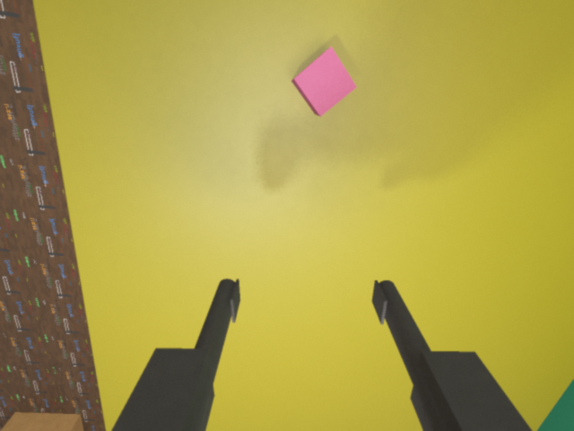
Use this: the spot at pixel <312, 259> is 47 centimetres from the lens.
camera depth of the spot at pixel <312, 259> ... 47 centimetres
